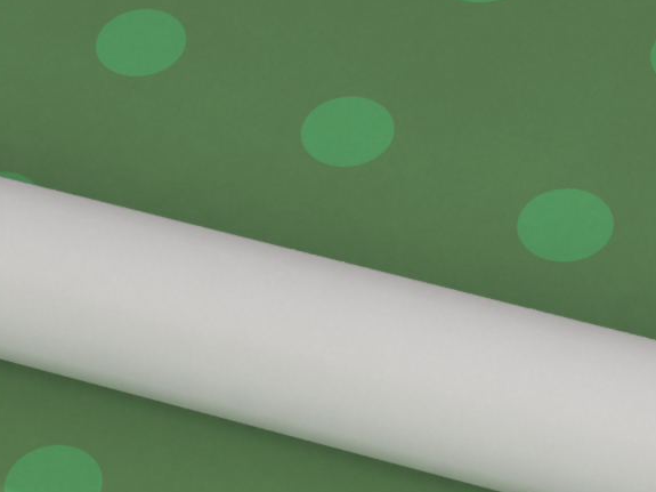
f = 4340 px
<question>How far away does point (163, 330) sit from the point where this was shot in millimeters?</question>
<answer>585 millimetres</answer>
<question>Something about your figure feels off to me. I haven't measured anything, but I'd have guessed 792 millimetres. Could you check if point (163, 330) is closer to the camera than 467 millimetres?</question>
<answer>nope</answer>
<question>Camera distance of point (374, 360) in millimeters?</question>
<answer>575 millimetres</answer>
